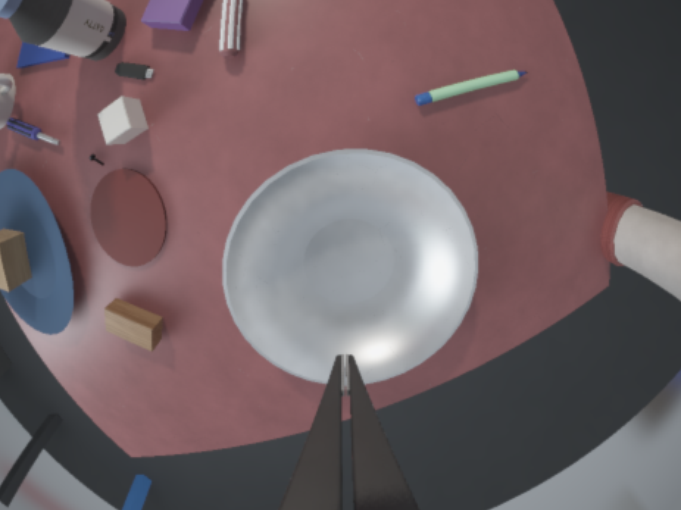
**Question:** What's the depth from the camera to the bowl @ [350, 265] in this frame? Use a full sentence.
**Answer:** The bowl @ [350, 265] is at a depth of 267 mm.

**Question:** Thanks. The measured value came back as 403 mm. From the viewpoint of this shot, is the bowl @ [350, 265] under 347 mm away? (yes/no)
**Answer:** no

